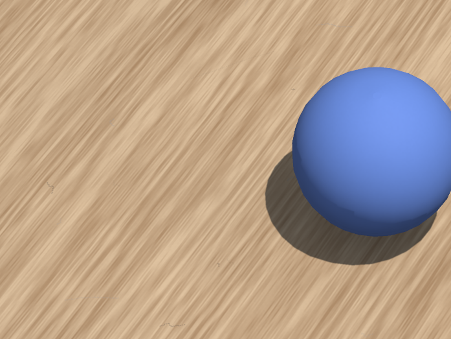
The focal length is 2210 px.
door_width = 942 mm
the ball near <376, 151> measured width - 46 mm.
